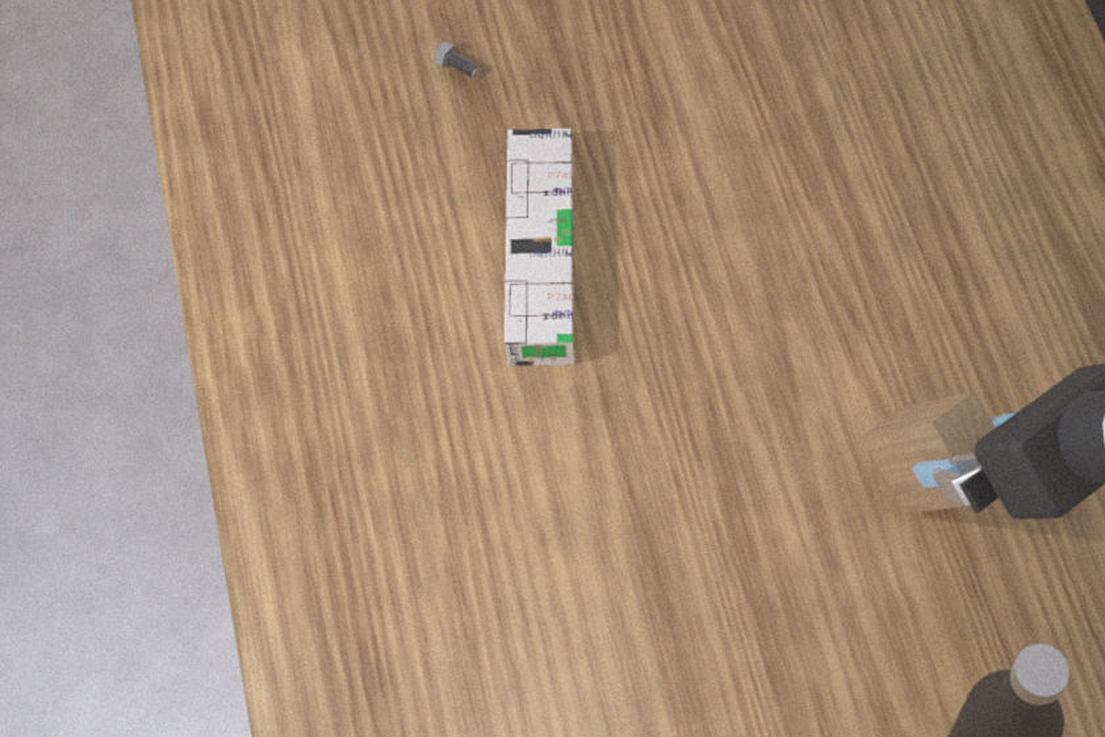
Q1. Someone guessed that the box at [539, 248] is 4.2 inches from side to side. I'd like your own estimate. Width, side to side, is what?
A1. 2 inches

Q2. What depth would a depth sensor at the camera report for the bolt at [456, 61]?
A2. 58.8 inches

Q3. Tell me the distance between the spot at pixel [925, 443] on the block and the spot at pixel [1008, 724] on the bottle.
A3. 8.9 inches

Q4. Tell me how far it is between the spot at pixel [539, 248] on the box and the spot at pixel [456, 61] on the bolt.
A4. 8.2 inches

